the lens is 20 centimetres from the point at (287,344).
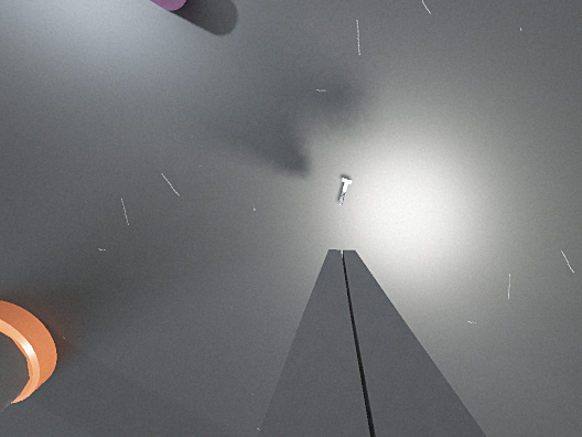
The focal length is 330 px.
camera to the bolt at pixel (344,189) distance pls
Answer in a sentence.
That's 16.2 centimetres.
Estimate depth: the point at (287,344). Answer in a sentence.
That's 20 centimetres.
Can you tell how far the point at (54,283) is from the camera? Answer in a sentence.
The depth is 20.7 centimetres.
